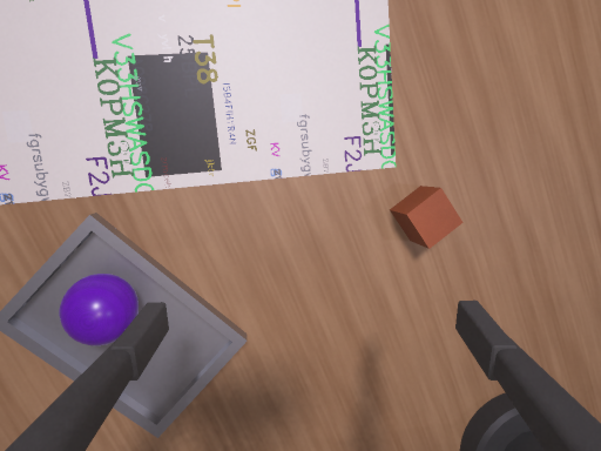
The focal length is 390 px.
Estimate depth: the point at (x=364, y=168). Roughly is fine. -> 26 cm
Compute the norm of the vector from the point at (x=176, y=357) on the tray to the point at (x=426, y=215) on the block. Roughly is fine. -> 18 cm
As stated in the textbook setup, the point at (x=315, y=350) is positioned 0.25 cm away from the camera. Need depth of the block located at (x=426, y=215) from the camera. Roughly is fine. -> 24 cm
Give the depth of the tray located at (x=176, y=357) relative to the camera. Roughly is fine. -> 25 cm
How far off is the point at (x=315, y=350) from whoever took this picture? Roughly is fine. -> That 0.25 cm doesn't fit this picture. I'd estimate 27 cm.
